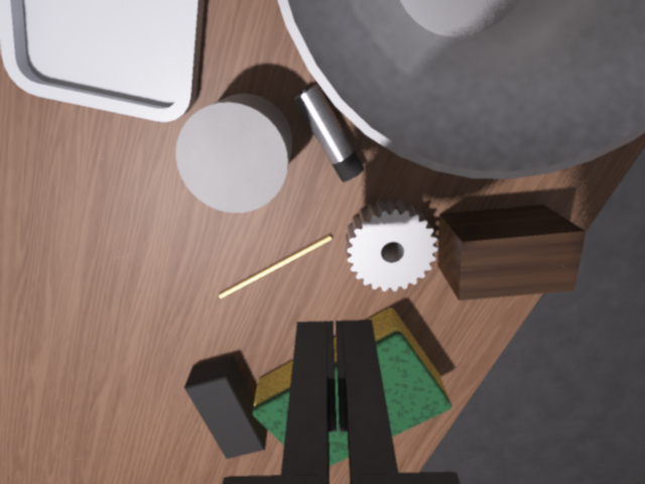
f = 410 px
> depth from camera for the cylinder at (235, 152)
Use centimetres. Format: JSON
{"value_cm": 17.8}
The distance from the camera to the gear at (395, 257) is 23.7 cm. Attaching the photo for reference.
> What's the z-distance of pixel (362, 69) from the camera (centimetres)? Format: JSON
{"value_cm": 18.1}
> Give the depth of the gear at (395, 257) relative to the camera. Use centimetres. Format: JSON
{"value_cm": 23.7}
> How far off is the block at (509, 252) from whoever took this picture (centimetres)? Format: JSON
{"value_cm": 20.8}
